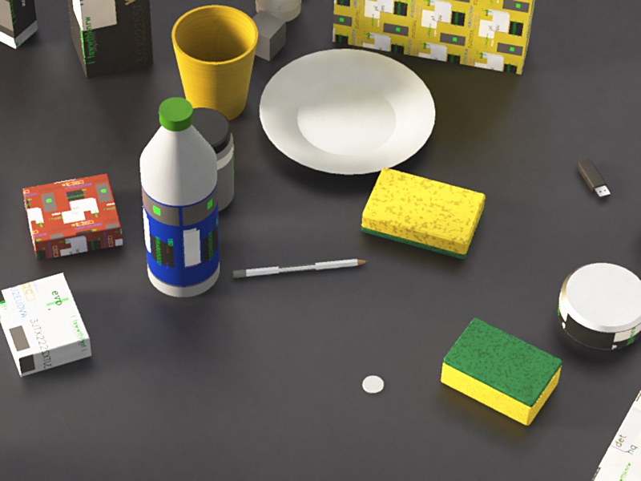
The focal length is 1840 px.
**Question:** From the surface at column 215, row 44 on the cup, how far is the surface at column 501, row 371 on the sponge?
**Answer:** 49 centimeters

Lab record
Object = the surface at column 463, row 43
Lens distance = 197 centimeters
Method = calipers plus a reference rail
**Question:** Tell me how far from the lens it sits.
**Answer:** 197 centimeters

